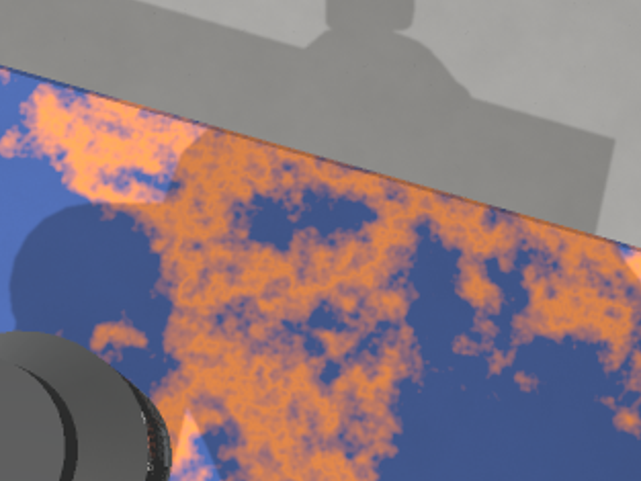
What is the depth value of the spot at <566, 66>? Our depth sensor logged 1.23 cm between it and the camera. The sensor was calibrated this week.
About 1.23 metres, going by the photo. Is 1.23 cm a typo?
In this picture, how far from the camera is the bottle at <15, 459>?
0.156 metres.
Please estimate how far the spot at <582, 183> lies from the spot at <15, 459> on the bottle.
1.107 metres.
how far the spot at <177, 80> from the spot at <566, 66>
0.468 metres.
